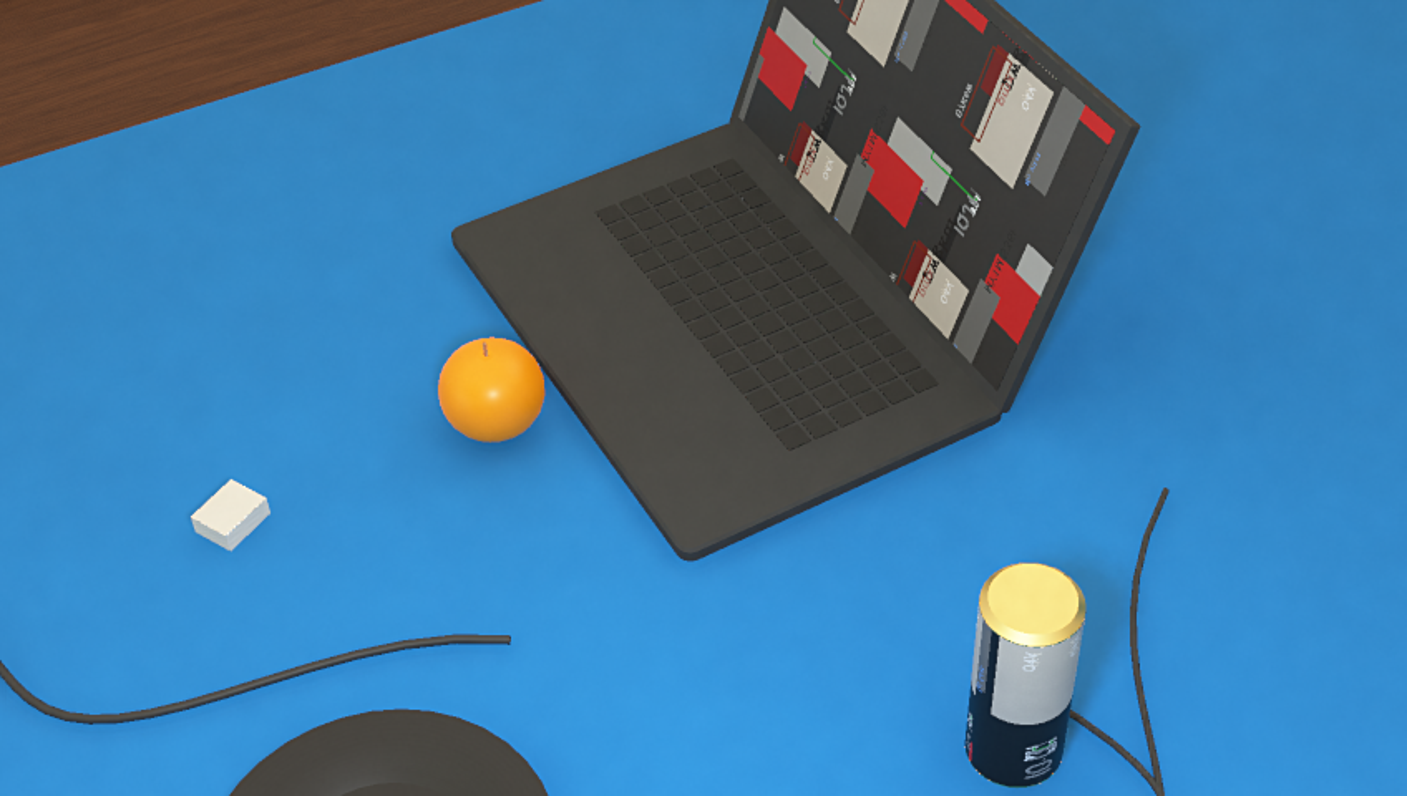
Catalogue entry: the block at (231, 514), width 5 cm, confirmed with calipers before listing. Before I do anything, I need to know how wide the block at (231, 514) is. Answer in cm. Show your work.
Real size: about 5.0 cm (your figure)
So the width is 5.0 cm.
